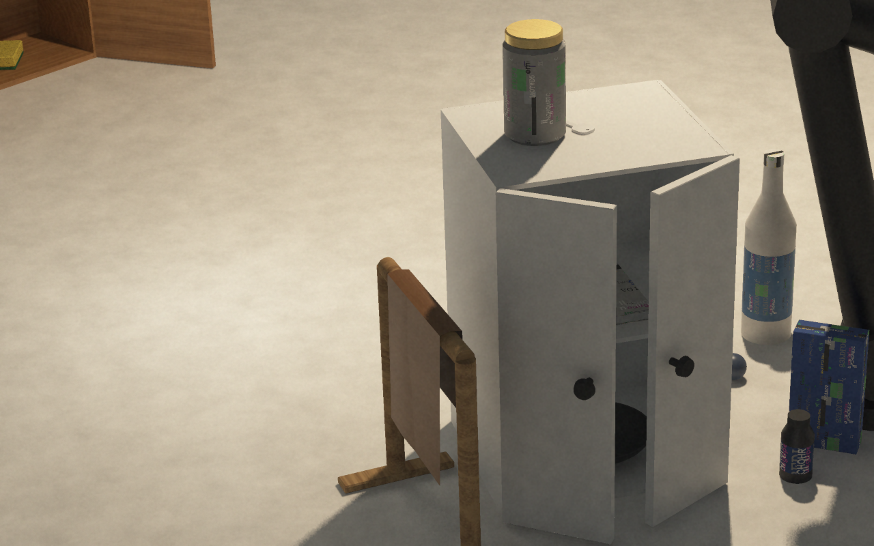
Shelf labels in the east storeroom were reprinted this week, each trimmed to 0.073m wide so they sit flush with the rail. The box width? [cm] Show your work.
Depth ≈ 284.7 cm
Edge pixels: (790, 384), (864, 389)
Size in the image = √((864 − 790)² + (389 − 384)²) = 74 px
Focal length ≈ 2090 px
True size = depth × size in the image / focal length = 284.7 × 74 / 2090 = 10.1 cm
